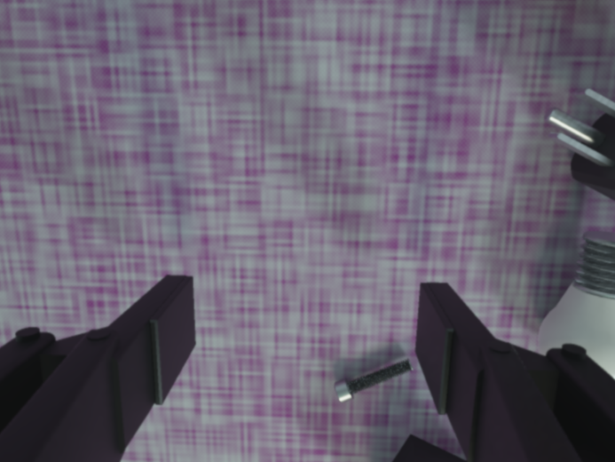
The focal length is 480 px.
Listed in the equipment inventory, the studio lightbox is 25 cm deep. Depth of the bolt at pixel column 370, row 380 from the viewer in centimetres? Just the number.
17
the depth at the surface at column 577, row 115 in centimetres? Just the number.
15.1
